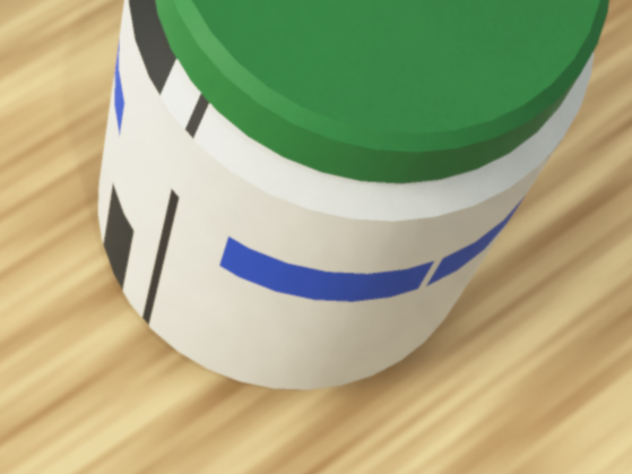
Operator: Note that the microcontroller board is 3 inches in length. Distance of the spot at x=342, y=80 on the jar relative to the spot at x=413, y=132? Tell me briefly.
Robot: Just about 0.5 inches.
